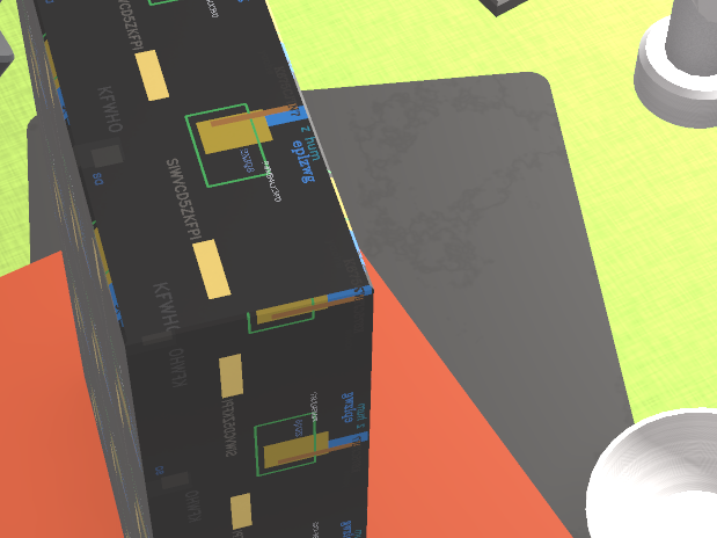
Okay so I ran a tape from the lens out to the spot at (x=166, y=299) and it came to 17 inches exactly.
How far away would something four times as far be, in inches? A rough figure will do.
68 inches
